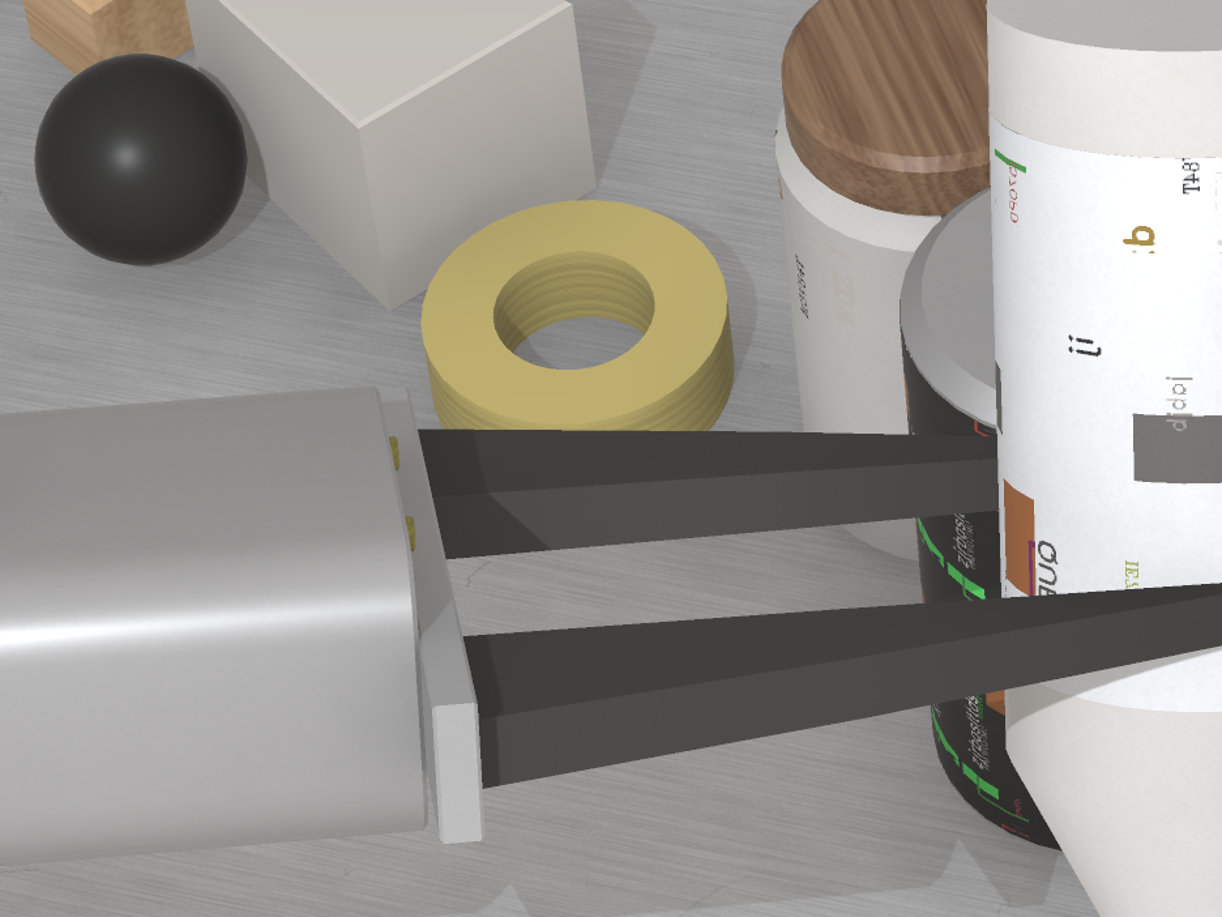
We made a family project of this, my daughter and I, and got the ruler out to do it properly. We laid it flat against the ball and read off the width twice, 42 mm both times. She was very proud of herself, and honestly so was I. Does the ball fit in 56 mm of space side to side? Yes
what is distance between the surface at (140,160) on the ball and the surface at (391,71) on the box 55 mm
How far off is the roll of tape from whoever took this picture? 1169 mm
